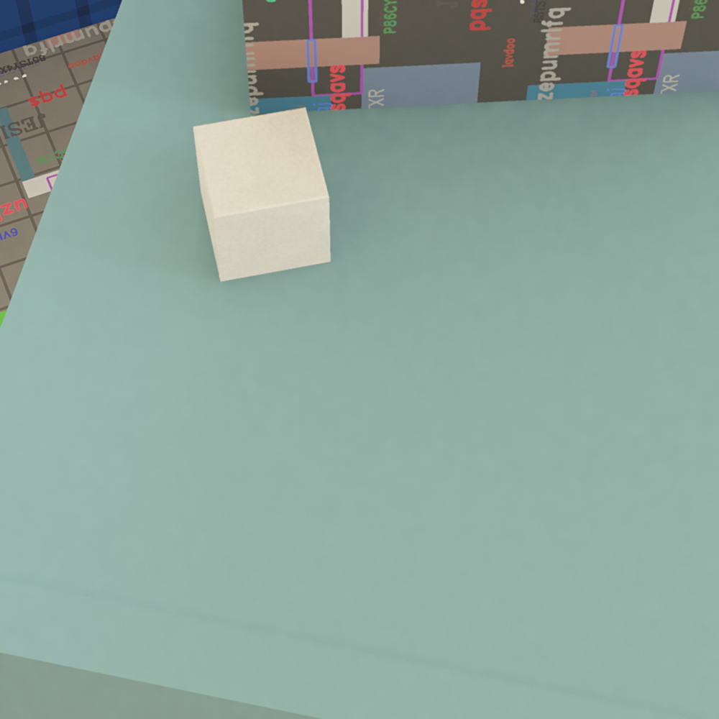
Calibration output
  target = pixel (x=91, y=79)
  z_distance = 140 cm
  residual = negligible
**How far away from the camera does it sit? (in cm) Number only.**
140

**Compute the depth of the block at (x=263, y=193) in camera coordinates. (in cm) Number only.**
46.6

